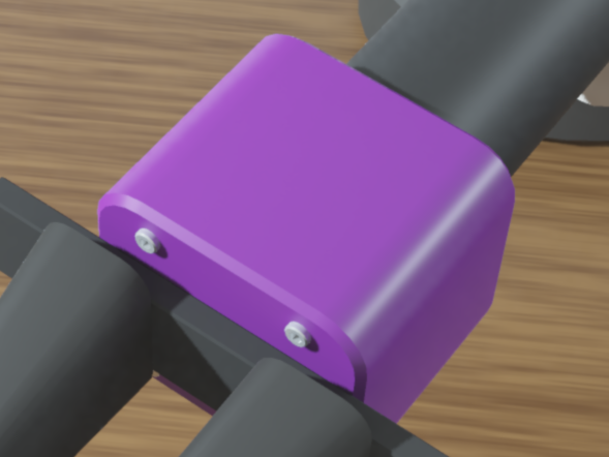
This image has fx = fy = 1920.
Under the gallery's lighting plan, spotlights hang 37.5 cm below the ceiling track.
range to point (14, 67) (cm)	60.8
